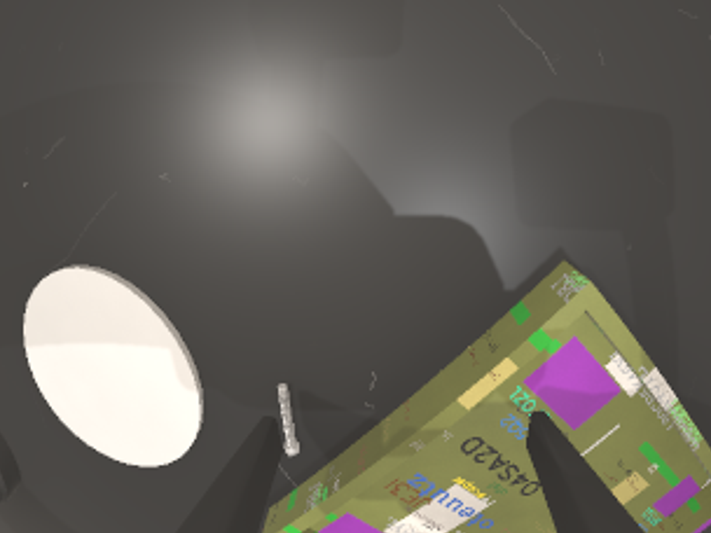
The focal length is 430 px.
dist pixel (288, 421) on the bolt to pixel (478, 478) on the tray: 8.5 centimetres.
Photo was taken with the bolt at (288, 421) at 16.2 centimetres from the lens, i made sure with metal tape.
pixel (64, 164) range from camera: 14.5 centimetres.
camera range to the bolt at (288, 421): 16.2 centimetres.
